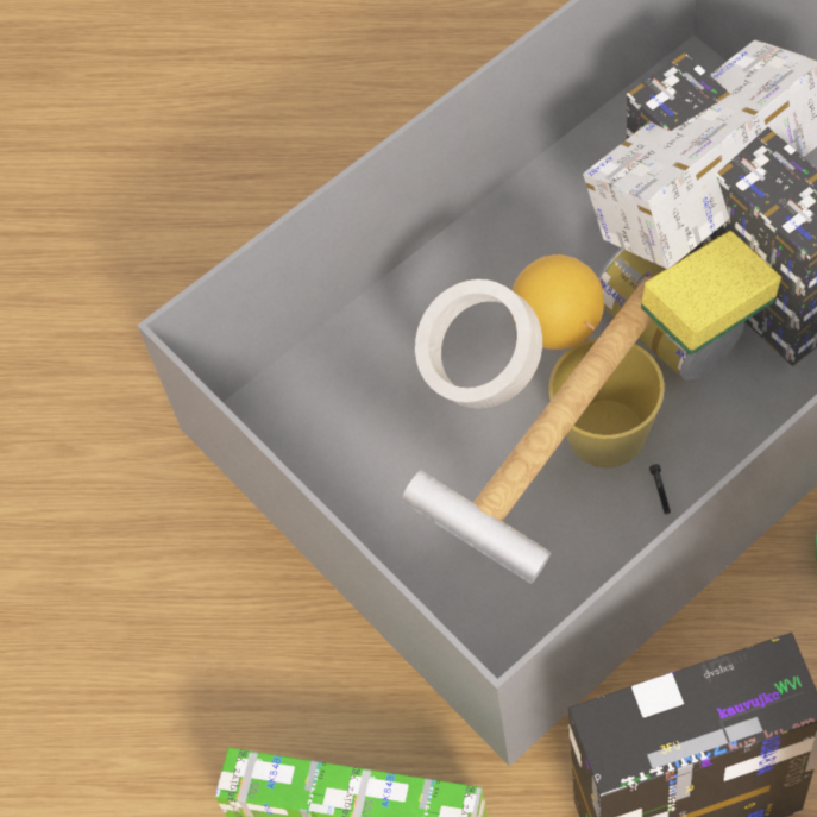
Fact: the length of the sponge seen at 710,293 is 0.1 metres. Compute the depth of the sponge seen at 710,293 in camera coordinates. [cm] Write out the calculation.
Real span = 10.0 cm (your figure)
Edge pixels: (658, 325), (762, 258)
Span in the image = √((762 − 658)² + (325 − 258)²) = 124 px
Focal length ≈ 1960 px
Depth = focal length × real span ÷ span in the image = 1960 × 10.0 ÷ 124 = 158.1 cm
